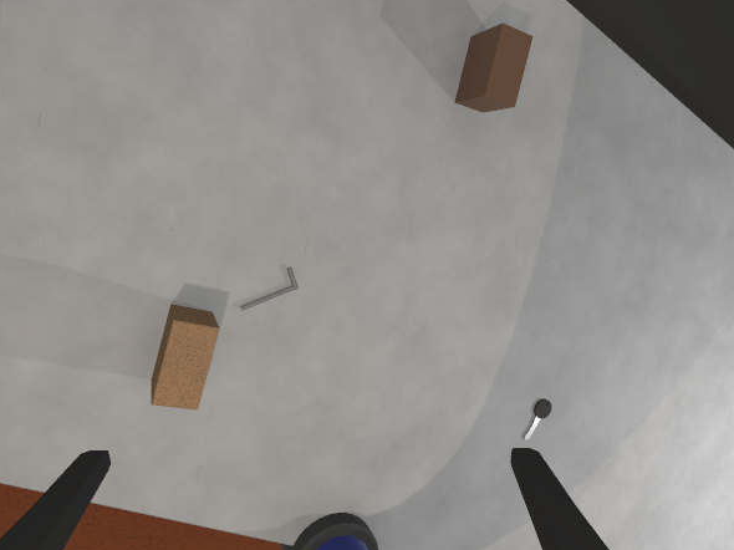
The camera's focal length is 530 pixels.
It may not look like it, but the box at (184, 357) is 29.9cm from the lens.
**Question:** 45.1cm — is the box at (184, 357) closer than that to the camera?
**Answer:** yes

